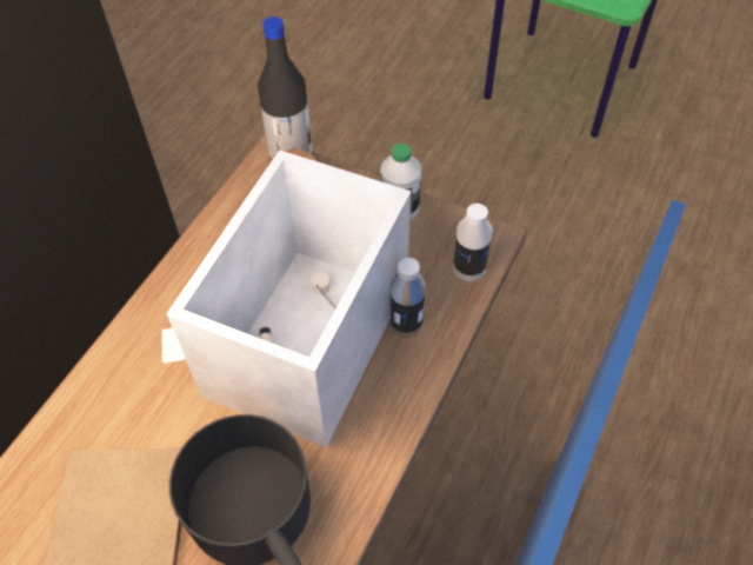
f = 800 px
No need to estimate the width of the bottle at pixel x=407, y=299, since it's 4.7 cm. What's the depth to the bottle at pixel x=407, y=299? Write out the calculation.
True span ≈ 4.7 cm (given)
Edge pixels: (391, 297), (424, 297)
Span in the image = 424 − 391 = 33 px
Distance = focal length × true span ÷ span in the image = 800 × 4.7 ÷ 33 = 113.9 cm
